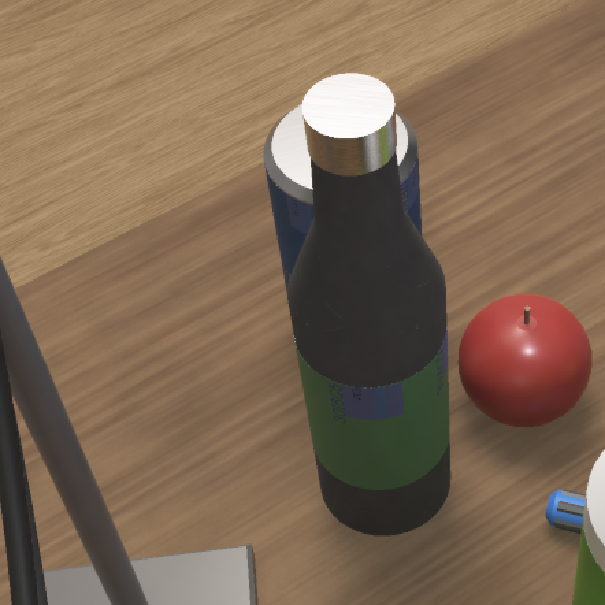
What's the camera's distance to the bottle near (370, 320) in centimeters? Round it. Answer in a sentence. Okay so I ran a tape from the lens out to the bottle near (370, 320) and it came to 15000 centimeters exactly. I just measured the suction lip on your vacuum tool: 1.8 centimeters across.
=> It looks closer to 51 centimeters, so I'd double-check that 15000 centimeters.
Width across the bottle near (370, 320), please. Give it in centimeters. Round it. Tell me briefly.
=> 6 centimeters
